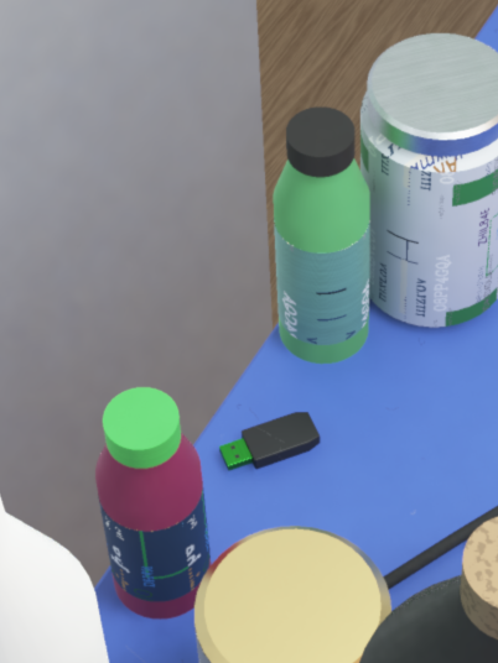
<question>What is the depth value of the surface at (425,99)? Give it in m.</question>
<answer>0.87</answer>
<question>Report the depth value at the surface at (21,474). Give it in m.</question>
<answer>1.596</answer>
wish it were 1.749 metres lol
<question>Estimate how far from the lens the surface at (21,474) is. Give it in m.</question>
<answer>1.596</answer>
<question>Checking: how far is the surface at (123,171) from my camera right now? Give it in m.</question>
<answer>1.547</answer>
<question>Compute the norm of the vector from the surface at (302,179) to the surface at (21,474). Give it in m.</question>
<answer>0.778</answer>
